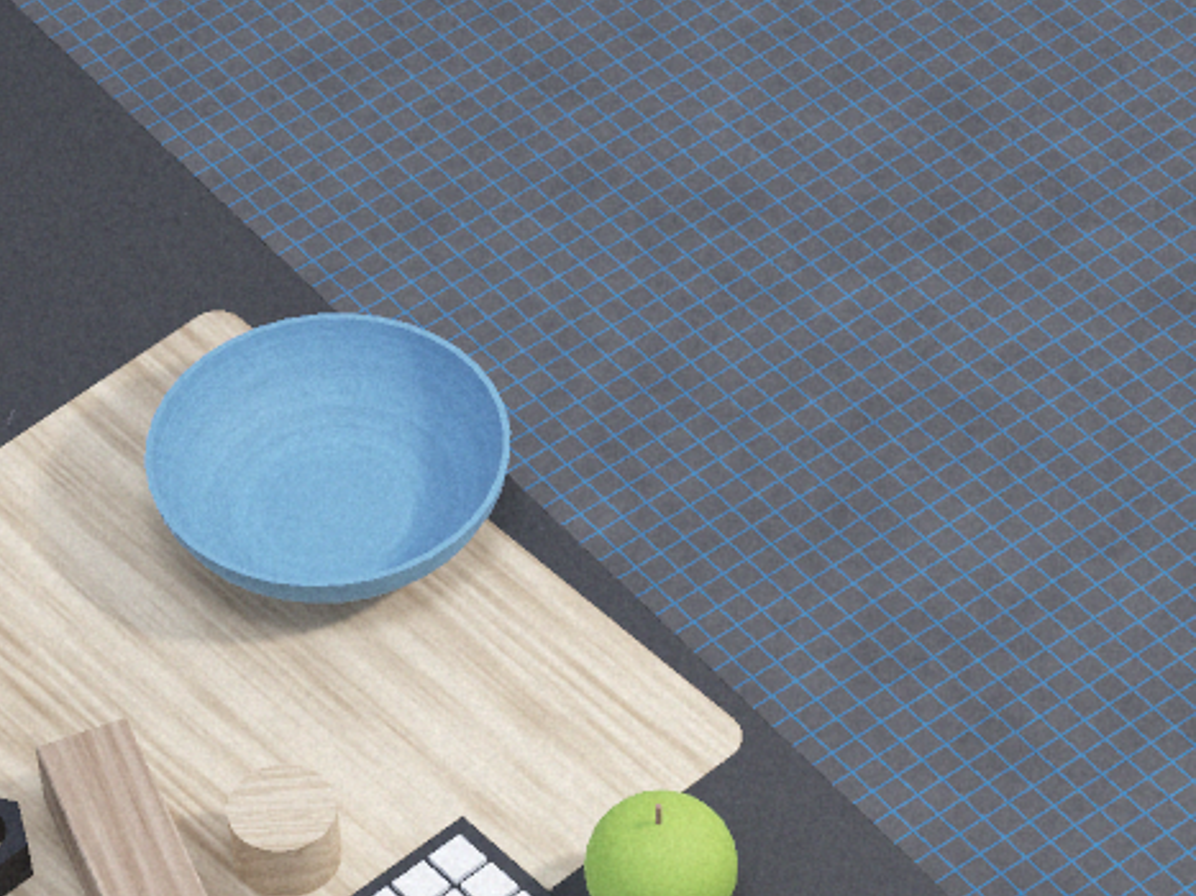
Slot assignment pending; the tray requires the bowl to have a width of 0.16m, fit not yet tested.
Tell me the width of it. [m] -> approx. 0.15m
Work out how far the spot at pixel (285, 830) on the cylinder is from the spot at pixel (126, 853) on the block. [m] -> approx. 0.06m
